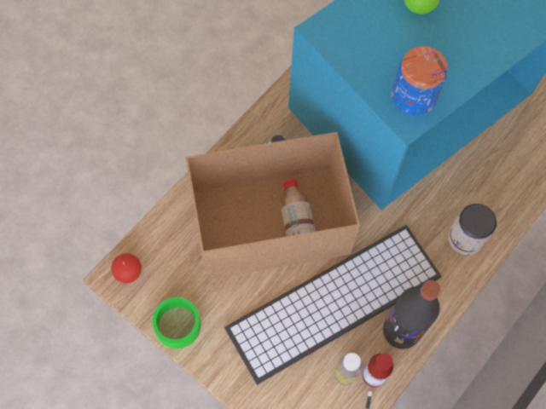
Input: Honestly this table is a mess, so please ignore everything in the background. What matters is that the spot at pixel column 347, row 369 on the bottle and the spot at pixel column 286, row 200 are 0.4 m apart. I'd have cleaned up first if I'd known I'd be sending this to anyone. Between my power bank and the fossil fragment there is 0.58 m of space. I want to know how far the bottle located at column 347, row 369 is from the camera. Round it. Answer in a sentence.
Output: The camera is separated from the bottle located at column 347, row 369 by 1.6 m.
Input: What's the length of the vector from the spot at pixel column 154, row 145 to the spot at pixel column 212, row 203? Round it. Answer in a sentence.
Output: A string stretched from the spot at pixel column 154, row 145 to the spot at pixel column 212, row 203 would measure 1 m.
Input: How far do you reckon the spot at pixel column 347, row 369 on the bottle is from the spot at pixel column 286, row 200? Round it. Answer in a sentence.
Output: Measured in 3D, the distance from the spot at pixel column 347, row 369 on the bottle to the spot at pixel column 286, row 200 is 0.4 m.
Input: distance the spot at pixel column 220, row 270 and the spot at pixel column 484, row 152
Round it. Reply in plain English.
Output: Straight-line distance, the spot at pixel column 220, row 270 to the spot at pixel column 484, row 152: 0.7 m.
